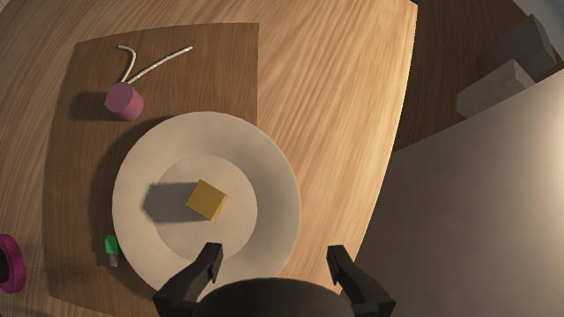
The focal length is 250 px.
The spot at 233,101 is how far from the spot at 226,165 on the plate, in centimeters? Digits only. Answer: 7.3
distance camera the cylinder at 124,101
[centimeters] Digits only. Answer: 22.1
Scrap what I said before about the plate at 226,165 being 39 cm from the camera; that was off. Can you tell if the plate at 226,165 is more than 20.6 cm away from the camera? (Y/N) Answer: Y
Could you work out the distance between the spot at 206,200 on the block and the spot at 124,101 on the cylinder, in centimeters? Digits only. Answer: 14
